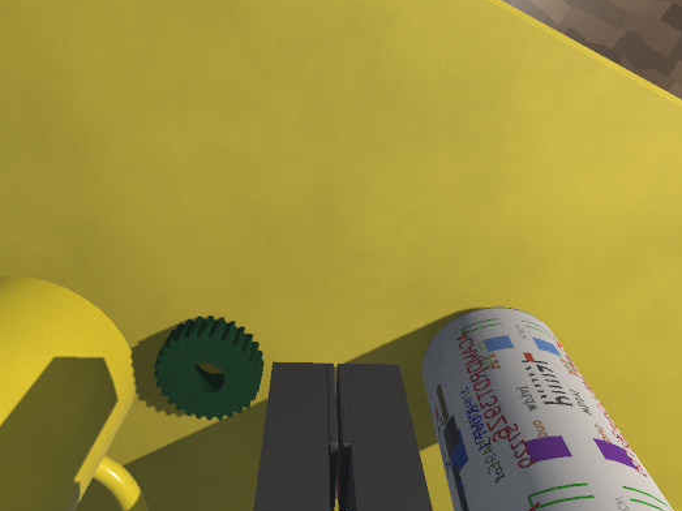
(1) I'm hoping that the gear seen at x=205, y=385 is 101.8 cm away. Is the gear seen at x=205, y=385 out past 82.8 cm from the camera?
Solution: nope
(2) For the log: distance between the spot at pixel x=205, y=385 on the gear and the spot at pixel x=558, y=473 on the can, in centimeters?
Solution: 13.5 cm
